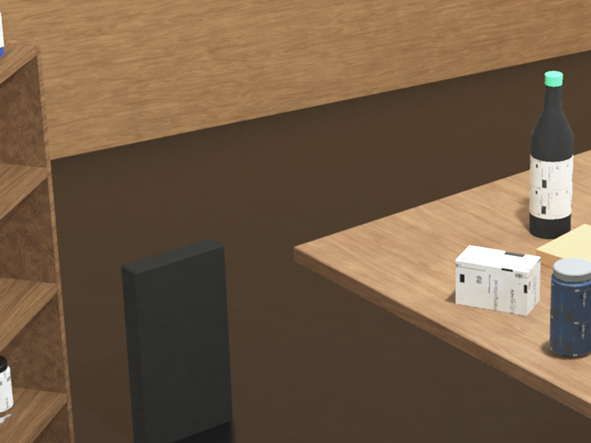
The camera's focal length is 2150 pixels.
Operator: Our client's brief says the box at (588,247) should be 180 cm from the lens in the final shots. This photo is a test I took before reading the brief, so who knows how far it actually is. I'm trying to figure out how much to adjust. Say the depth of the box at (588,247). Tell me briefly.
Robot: 378 cm, roughly.
